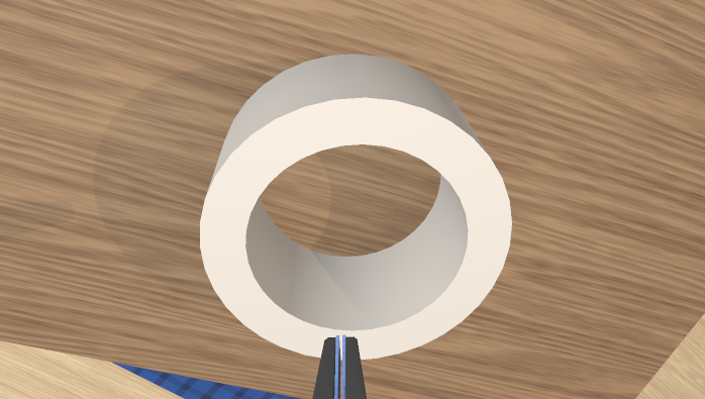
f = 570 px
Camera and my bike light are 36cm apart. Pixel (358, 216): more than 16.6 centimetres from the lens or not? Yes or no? yes
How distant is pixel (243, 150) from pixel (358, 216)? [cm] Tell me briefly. ~8.2 centimetres
